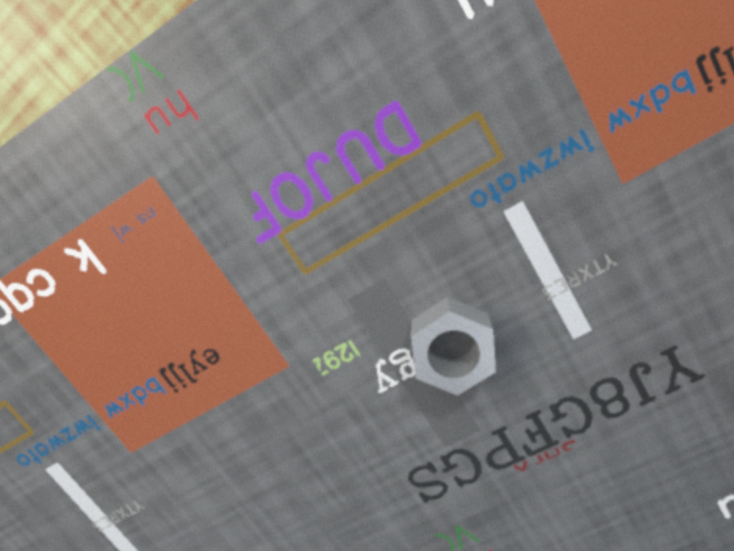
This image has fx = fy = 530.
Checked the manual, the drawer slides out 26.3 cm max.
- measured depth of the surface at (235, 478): 25.7 cm.
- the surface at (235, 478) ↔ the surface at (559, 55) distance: 23.2 cm.
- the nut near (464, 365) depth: 21.9 cm.
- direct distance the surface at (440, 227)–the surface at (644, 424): 12.8 cm.
